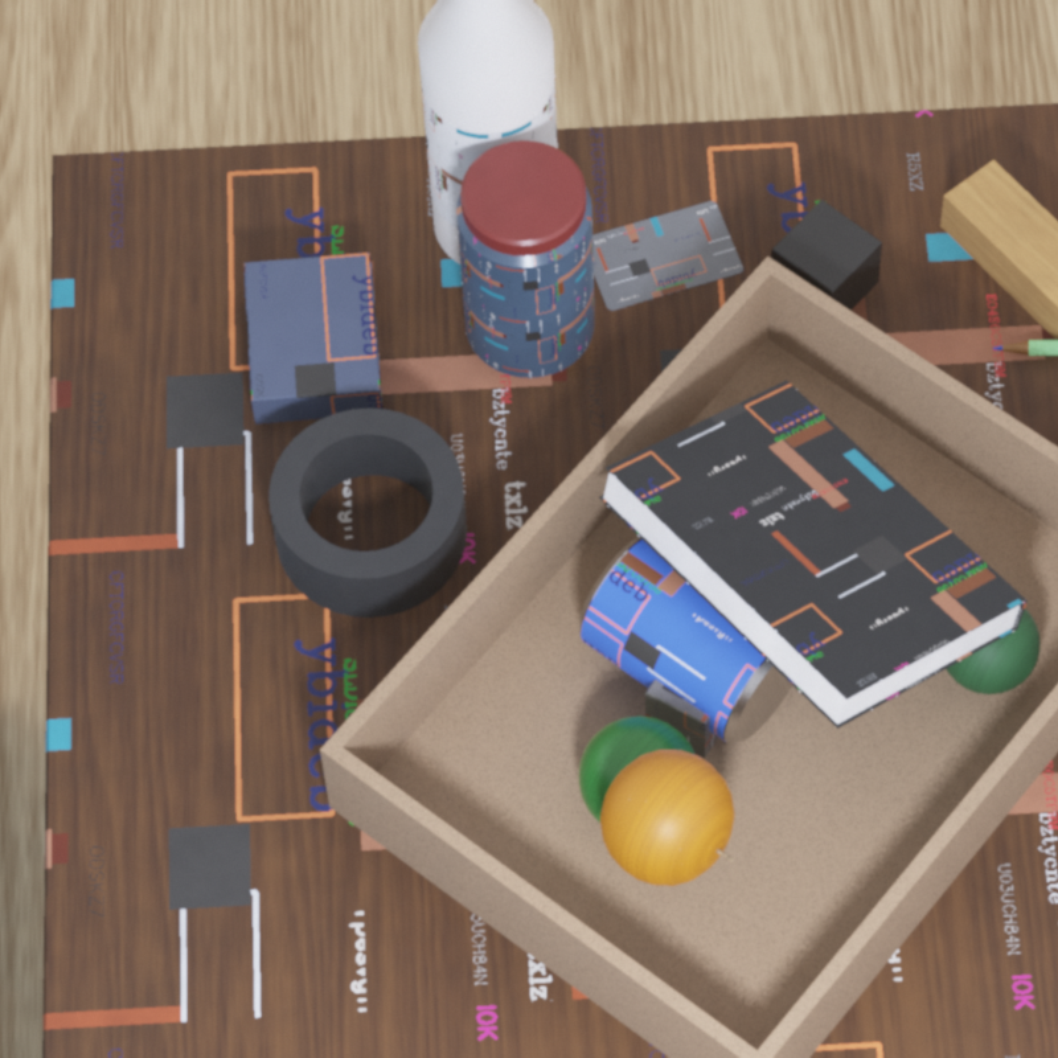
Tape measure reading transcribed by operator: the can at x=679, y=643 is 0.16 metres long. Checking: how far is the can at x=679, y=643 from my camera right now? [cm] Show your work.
True size = 16.0 cm (as stated)
Edge pixels: (599, 578), (758, 728)
Size in the image = sqrt((758 - 599)**2 + (728 - 578)**2) = 219 px
Focal length ~ 4040 px
Distance from the camera = focal length * true size / size in the image = 4040 * 16.0 / 219 = 295.2 cm
